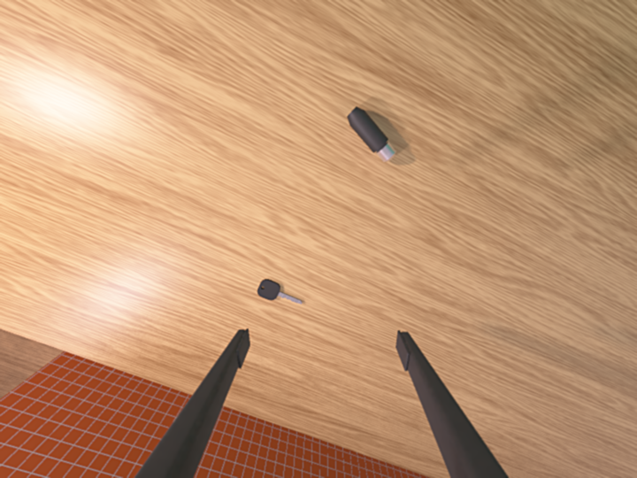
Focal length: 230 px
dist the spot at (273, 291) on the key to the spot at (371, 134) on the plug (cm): 18.4
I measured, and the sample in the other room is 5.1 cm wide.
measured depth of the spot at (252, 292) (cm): 26.4
